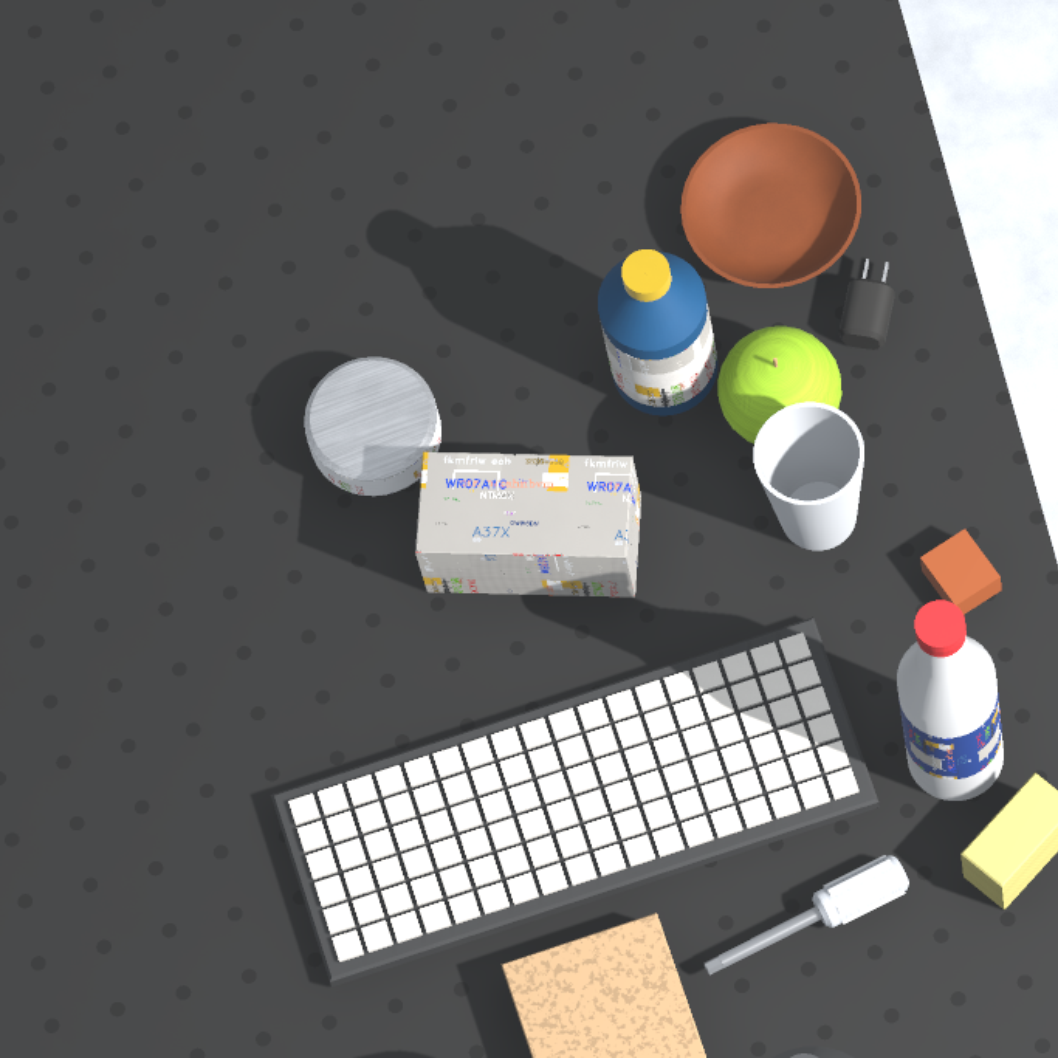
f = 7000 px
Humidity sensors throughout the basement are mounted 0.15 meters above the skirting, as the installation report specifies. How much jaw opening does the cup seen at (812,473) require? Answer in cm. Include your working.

Distance from the camera ≈ 438.7 cm
Edges: (758, 477), (862, 477)
Size in the image = 862 - 758 = 104 px
Real size = distance from the camera * size in the image / focal length = 438.7 * 104 / 7000 = 6.5 cm
